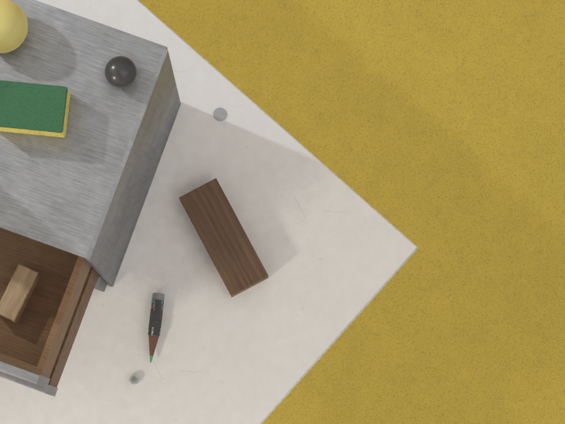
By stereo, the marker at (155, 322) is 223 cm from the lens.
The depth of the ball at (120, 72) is 194 cm.
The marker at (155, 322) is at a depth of 223 cm.
